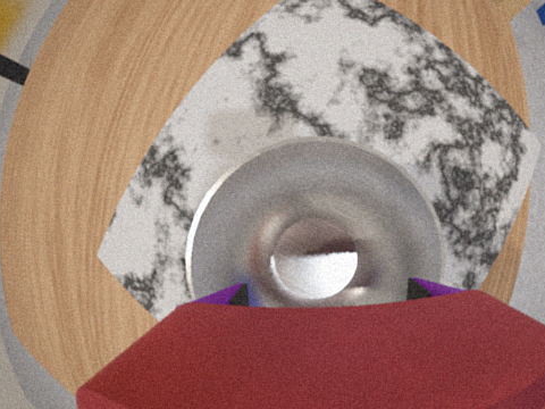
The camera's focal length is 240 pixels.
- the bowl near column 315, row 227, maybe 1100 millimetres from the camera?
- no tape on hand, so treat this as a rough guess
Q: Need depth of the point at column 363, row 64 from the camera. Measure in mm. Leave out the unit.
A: 184
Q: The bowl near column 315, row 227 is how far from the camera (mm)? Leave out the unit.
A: 184
